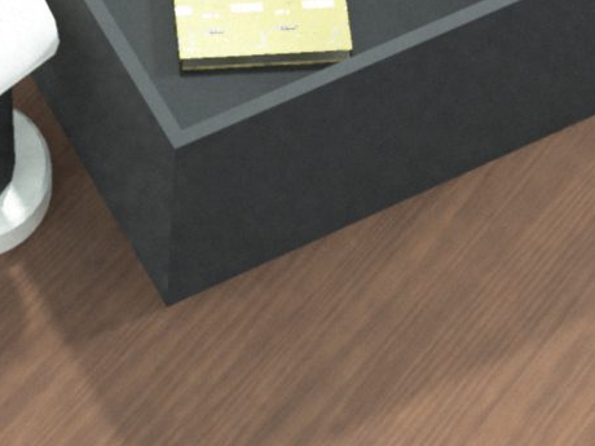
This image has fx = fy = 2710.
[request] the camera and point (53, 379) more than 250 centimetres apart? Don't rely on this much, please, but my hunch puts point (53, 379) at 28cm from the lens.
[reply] no
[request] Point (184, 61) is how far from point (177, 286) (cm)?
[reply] The straight-line distance between point (177, 286) and point (184, 61) is 20 centimetres.
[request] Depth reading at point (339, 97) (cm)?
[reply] The depth of point (339, 97) is 183 centimetres.
